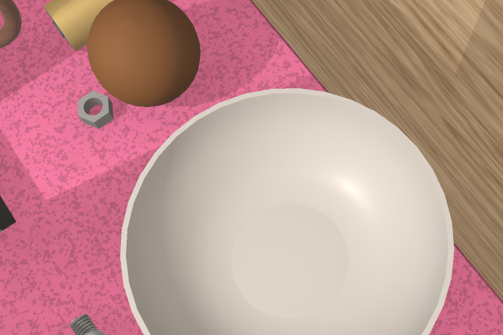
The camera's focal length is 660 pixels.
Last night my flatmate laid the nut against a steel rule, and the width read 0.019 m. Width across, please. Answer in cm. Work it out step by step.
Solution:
Real span ≈ 1.9 cm, as given
No estimate is needed, so the answer is 1.9 cm.
